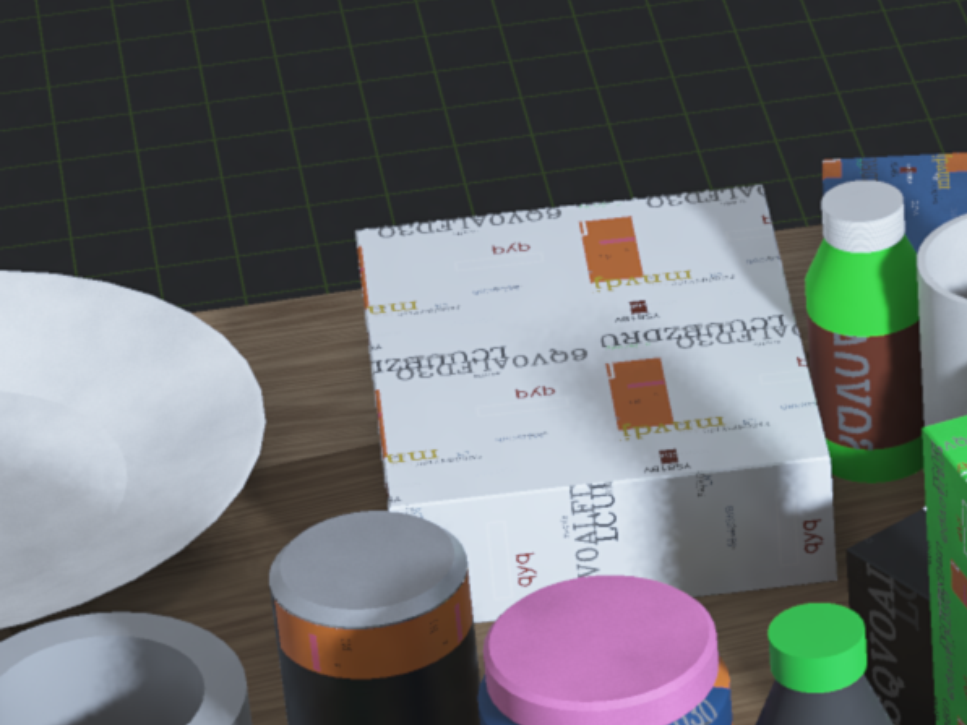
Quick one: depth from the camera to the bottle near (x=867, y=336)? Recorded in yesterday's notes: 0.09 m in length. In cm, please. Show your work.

Physical span = 9.0 cm (given)
Edge pixels: (856, 182), (870, 482)
Span in pixels = √((870 − 856)² + (482 − 182)²) = 300 px
Focal length ≈ 5440 px
Depth = focal length × physical span ÷ span in pixels = 5440 × 9.0 ÷ 300 = 163.2 cm
